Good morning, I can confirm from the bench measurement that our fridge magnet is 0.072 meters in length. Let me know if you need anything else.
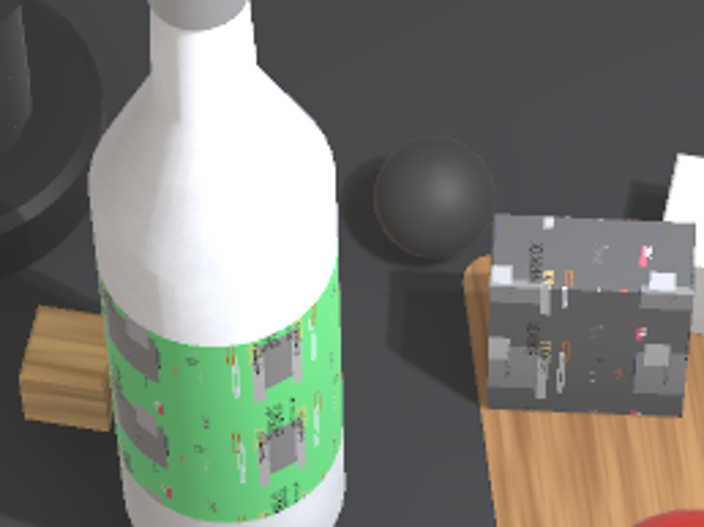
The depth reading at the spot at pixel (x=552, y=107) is 1.6 meters.
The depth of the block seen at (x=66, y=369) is 1.5 meters.
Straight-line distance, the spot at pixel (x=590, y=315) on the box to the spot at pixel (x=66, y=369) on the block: 0.2 meters.
